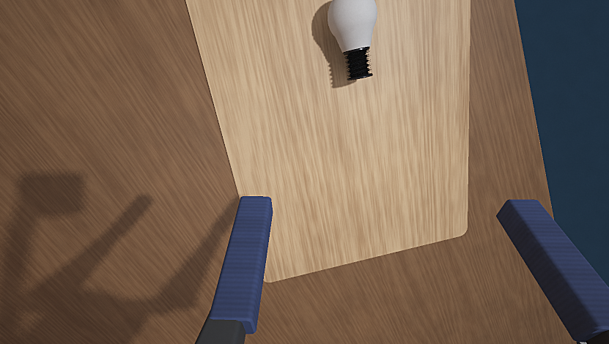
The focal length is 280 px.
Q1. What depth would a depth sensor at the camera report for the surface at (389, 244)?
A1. 35.8 cm

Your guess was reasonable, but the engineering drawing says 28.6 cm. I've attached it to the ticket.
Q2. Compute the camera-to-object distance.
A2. 28.6 cm

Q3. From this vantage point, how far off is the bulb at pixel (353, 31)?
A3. 19.2 cm

